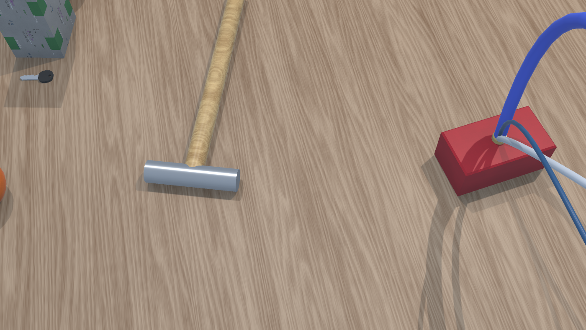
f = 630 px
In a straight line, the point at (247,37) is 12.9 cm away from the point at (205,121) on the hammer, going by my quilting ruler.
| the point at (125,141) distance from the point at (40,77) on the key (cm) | 12.6 |
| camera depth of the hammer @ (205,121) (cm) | 58.7 |
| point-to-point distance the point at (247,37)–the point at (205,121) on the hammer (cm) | 12.9 |
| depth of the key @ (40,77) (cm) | 64.1 |
